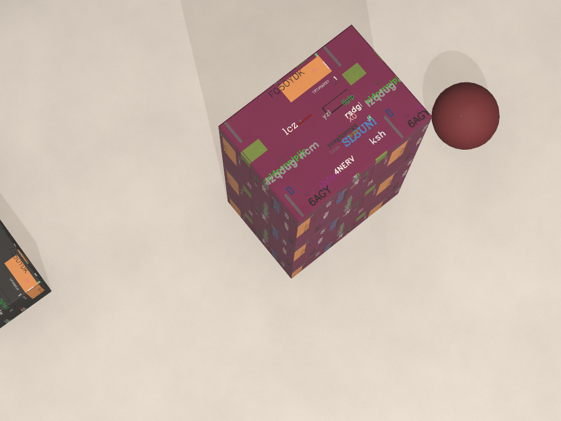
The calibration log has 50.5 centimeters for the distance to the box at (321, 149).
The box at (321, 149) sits 50.5 centimeters from the camera.
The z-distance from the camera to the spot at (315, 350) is 62.2 centimeters.
